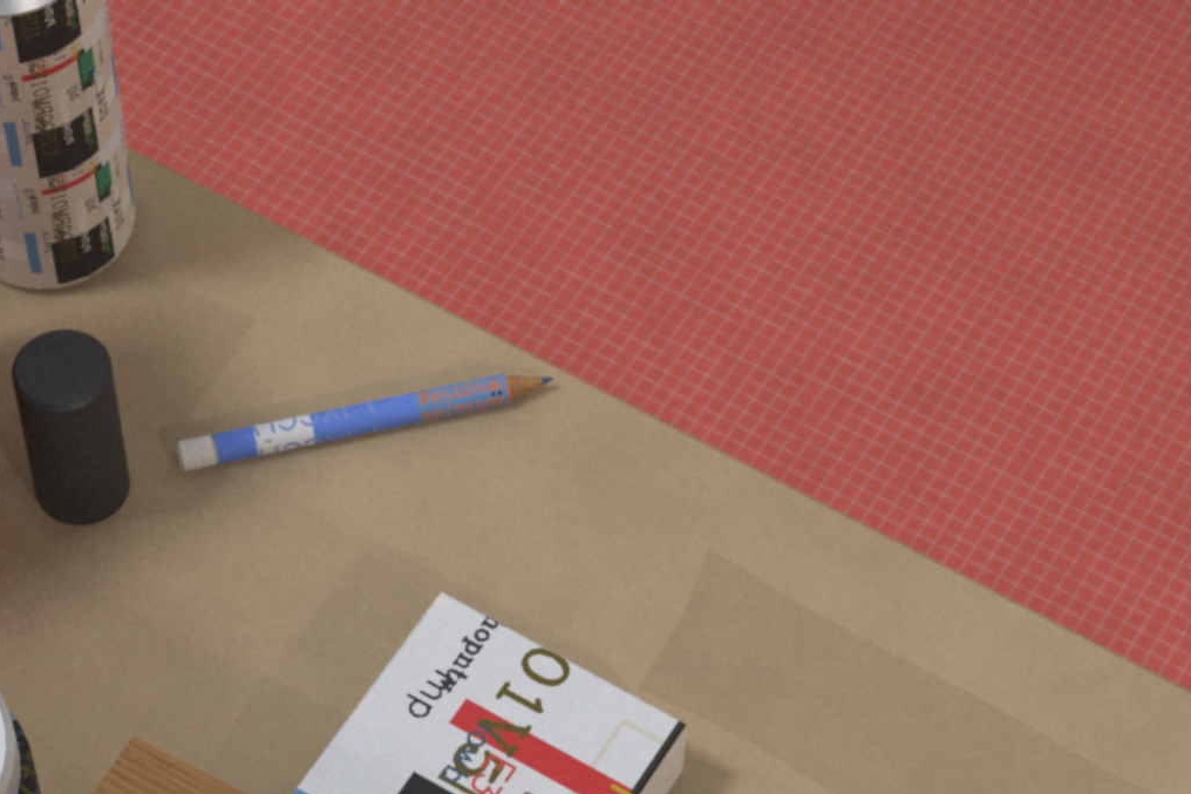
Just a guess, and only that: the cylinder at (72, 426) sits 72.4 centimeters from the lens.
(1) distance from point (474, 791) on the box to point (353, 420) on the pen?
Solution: 13.8 centimeters
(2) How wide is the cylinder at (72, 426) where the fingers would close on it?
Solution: 2.7 centimeters
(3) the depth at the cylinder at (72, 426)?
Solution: 96.7 centimeters
